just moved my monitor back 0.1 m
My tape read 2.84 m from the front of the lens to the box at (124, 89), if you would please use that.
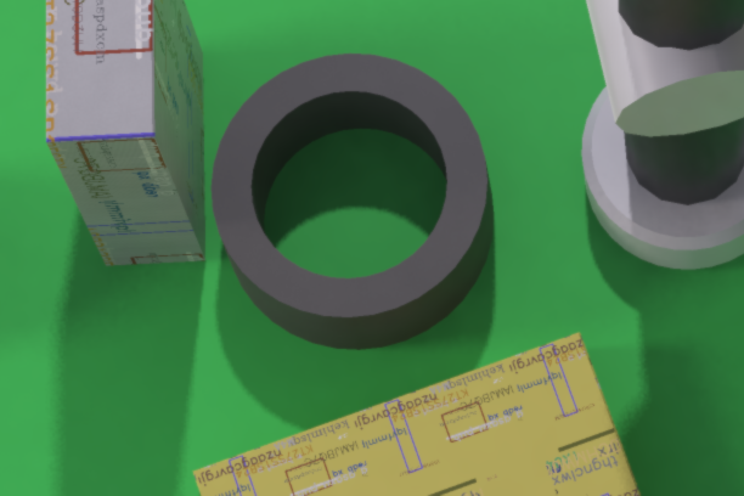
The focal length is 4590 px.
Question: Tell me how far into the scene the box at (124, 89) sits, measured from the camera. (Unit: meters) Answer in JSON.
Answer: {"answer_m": 2.84}

